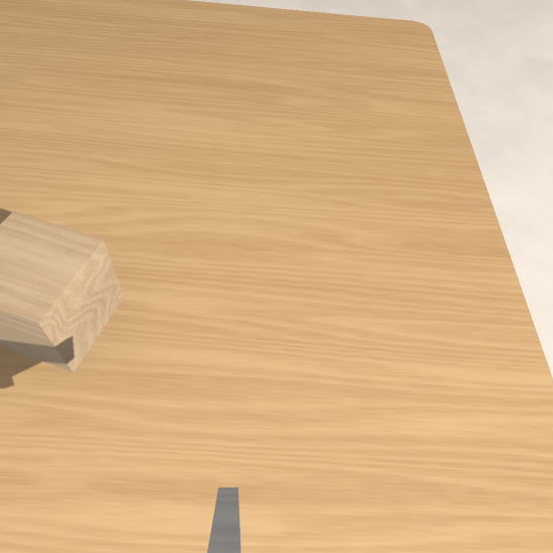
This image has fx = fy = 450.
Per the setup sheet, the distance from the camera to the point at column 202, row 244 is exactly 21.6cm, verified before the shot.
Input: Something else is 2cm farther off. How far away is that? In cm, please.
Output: 23.6cm
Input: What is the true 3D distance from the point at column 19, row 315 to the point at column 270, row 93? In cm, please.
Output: about 21.5cm
